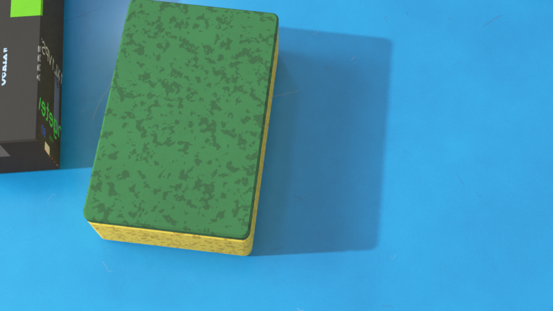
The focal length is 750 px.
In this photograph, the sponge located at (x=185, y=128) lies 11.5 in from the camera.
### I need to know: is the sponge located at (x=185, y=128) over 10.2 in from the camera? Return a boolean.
true

